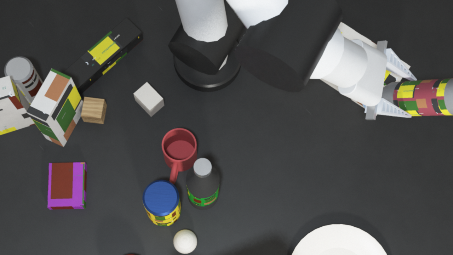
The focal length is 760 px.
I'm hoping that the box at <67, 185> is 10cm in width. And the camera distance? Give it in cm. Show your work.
Real size ≈ 7.2 cm
Endpoints: (48, 185), (86, 186)
Size in pixels = √((86 − 48)² + (186 − 185)²) = 38 px
Distance from the camera = focal length × real size / size in pixels = 760 × 7.2 / 38 = 144.0 cm
